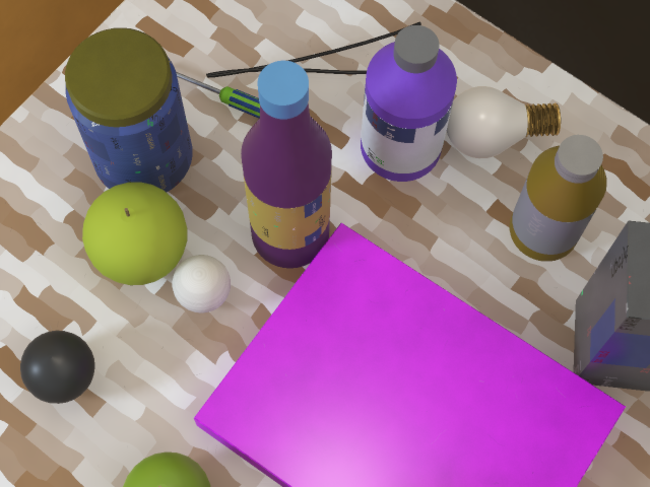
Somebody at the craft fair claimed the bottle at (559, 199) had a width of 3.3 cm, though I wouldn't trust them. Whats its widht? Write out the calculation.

Distance ≈ 80.4 cm
Endpoints: (526, 180), (592, 213)
Apparent span = √((592 − 526)² + (213 − 180)²) = 74 px
Focal length ≈ 1160 px
Physical span = distance × apparent span / focal length = 80.4 × 74 / 1160 = 5.1 cm
